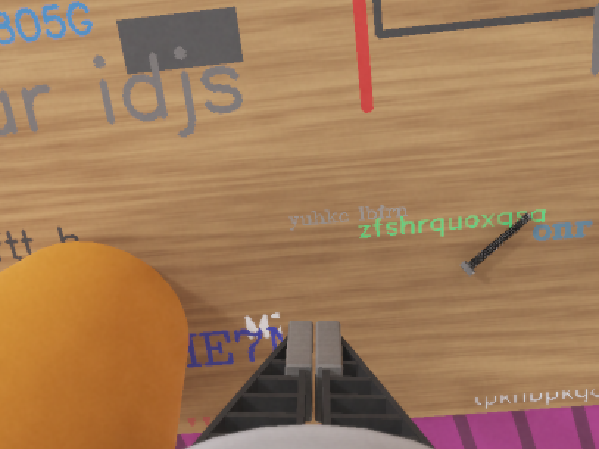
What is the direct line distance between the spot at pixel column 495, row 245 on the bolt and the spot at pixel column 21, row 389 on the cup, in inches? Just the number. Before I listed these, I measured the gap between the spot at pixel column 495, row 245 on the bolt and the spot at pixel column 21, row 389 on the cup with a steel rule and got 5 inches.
5
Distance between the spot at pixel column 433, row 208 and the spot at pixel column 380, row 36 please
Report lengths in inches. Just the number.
1.9
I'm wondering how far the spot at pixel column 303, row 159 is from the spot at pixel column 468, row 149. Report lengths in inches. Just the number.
1.8
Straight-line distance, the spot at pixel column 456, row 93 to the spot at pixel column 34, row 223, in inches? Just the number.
4.9
